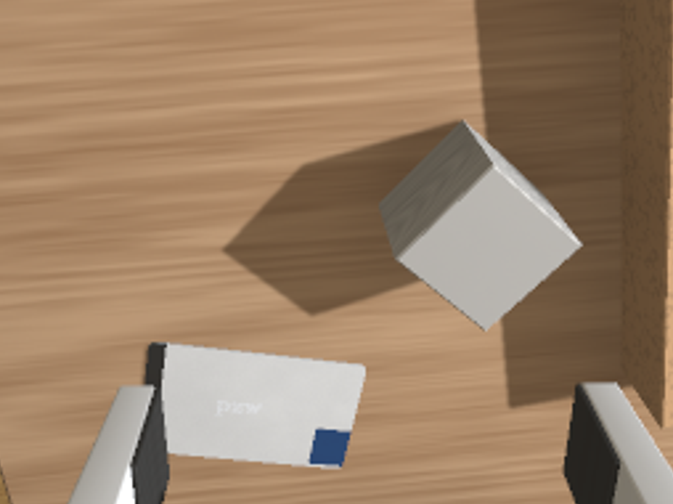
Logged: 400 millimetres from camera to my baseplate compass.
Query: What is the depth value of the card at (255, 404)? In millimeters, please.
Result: 323 millimetres
